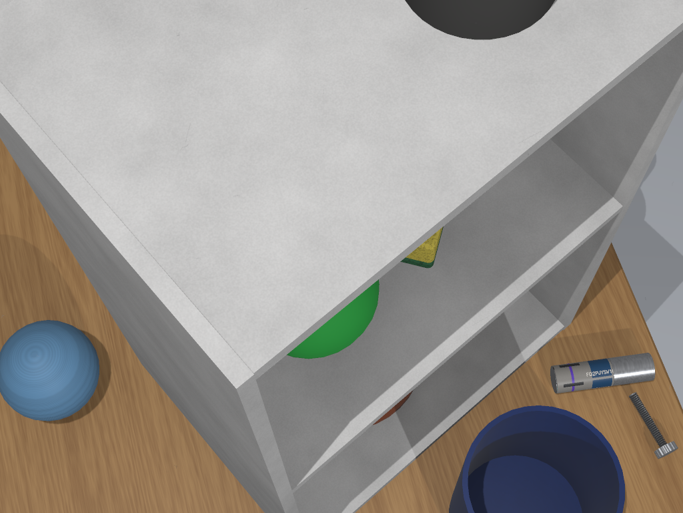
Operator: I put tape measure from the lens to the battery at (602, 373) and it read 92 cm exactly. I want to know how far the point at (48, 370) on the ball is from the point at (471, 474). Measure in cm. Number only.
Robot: 35.2
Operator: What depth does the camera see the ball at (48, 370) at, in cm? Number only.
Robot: 87.3
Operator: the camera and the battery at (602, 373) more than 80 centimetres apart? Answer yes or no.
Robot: yes
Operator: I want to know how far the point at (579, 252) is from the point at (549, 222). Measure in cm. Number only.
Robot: 11.3
